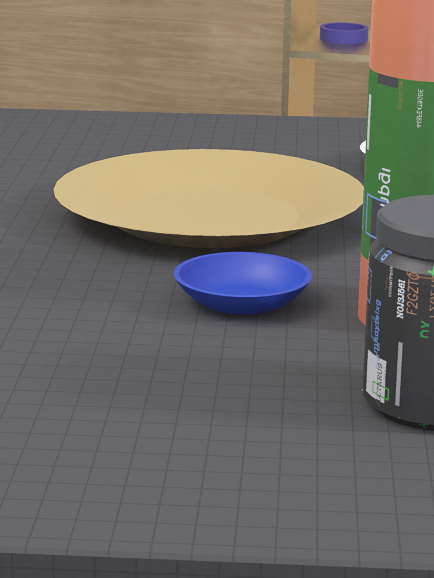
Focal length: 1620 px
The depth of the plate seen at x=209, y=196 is 1185 mm.
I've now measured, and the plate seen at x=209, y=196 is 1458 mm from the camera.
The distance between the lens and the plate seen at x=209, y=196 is 1458 mm.
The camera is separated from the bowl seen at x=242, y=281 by 1236 mm.
